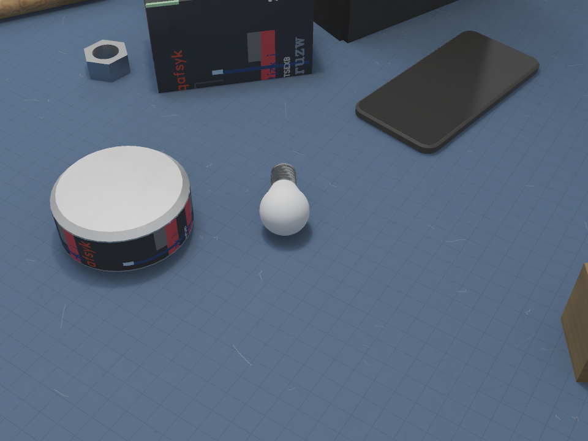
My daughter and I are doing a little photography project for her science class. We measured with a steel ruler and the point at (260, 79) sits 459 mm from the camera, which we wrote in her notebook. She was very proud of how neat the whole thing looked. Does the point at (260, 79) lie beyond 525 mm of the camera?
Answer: Nope.
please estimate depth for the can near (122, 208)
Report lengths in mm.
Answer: 344 mm.
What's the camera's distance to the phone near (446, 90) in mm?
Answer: 443 mm.
